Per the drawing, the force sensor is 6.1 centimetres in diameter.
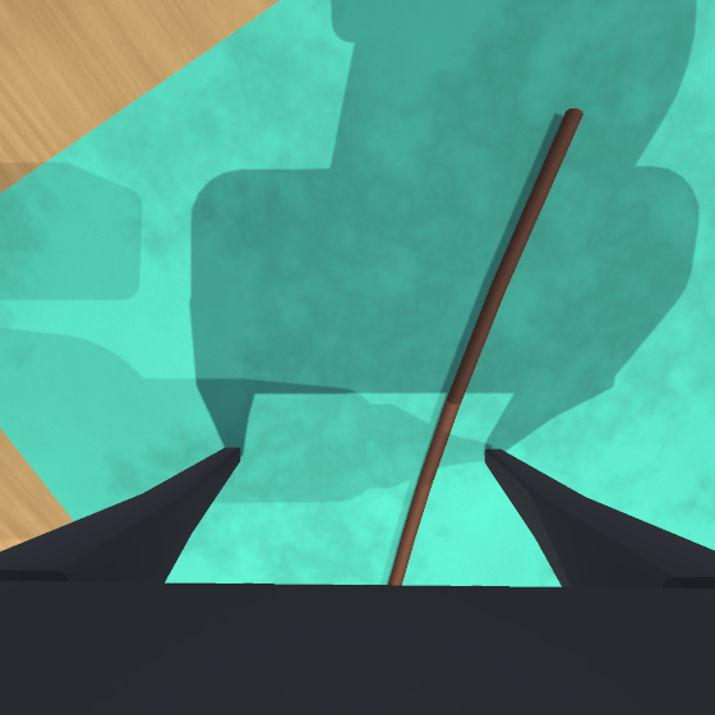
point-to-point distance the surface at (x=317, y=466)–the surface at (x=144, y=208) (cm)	11.6
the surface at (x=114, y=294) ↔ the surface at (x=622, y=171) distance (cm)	18.9
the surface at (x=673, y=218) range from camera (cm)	12.3
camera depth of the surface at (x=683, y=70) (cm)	11.5
